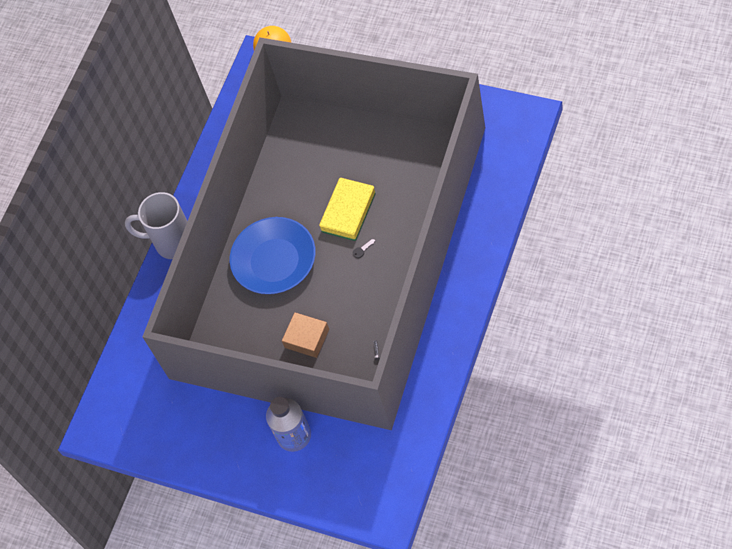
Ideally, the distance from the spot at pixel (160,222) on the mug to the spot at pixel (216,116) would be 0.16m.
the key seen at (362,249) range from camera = 2.74m
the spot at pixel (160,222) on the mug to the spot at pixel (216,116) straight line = 0.25m
